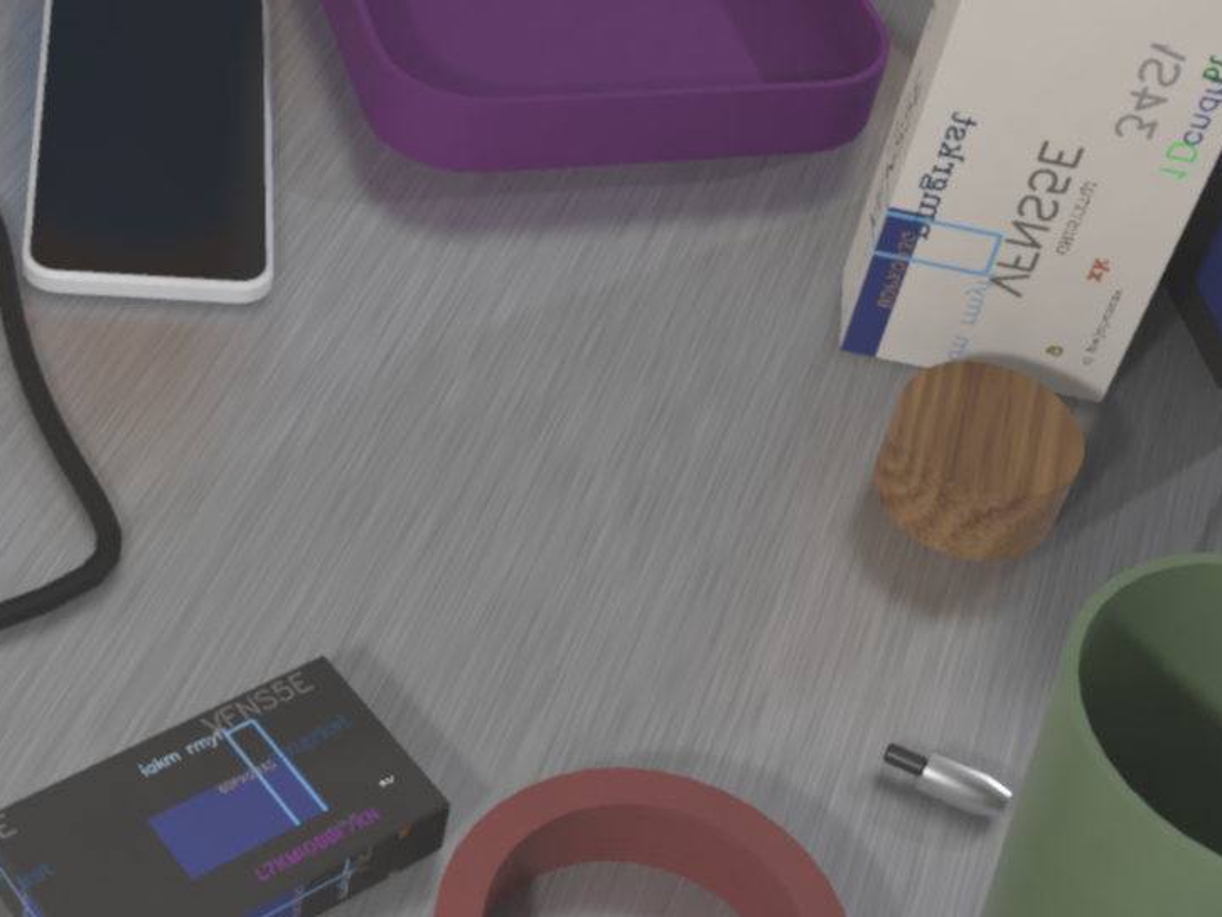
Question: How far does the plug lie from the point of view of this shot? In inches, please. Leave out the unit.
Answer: 22.6

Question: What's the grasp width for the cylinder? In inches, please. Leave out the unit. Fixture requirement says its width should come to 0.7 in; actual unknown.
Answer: 2.1

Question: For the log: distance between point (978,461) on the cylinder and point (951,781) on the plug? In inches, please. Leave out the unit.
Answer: 4.1

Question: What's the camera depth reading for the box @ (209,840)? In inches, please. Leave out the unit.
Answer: 20.4

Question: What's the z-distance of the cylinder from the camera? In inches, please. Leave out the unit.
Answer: 24.8

